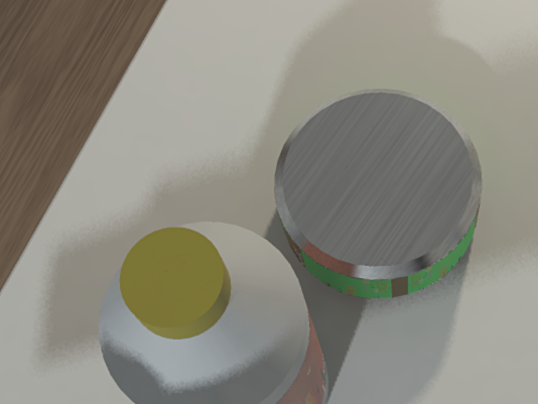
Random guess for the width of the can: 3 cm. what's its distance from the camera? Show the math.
True size ≈ 8.4 cm
Endpoints: (274, 193), (481, 193)
Size in pixels = 481 − 274 = 207 px
Focal length ≈ 1030 px
Distance from the camera = focal length × true size ÷ size in pixels = 1030 × 8.4 ÷ 207 = 41.8 cm
